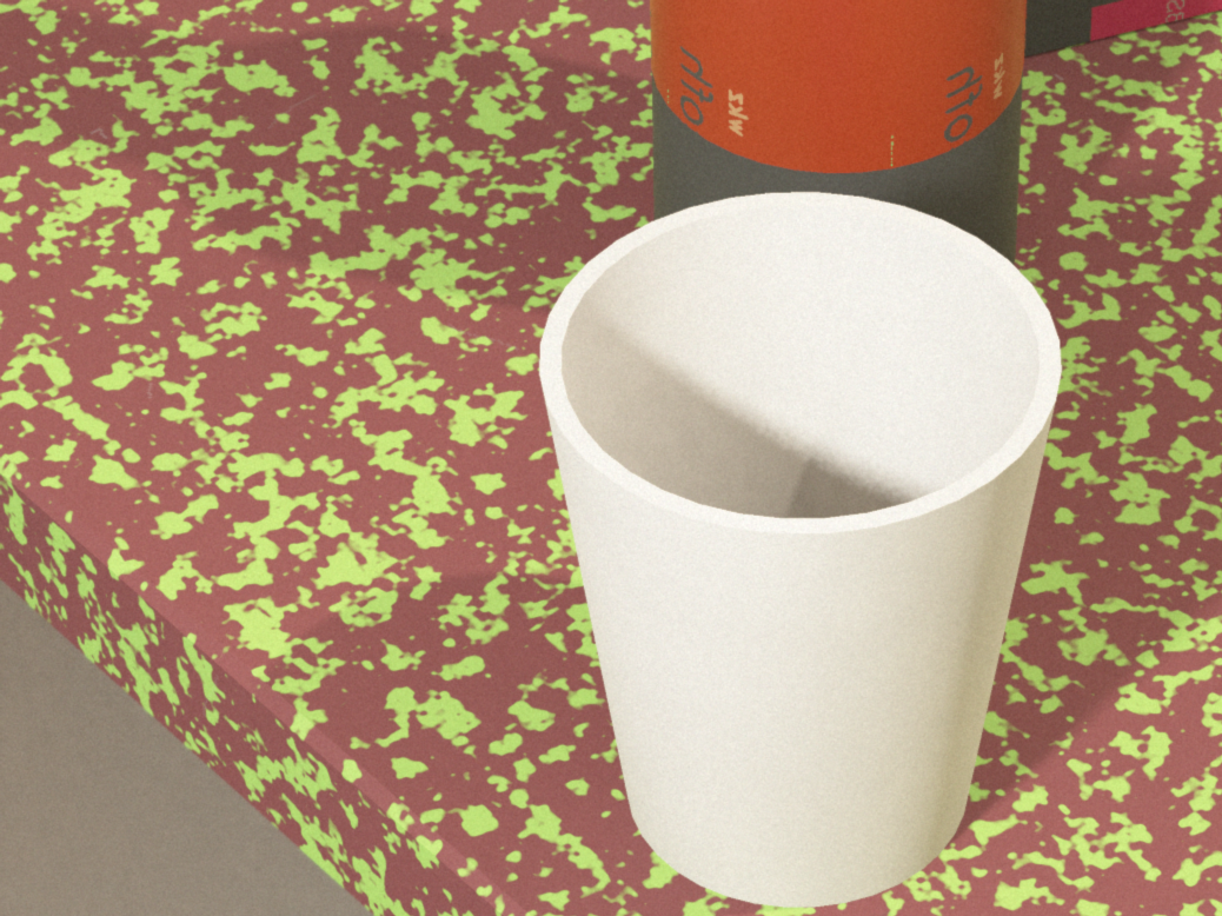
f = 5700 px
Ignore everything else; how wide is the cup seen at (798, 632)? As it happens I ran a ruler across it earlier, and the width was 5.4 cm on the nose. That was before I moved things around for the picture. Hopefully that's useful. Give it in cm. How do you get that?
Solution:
True size = 5.4 cm (from the question)
Answer: 5.4 cm
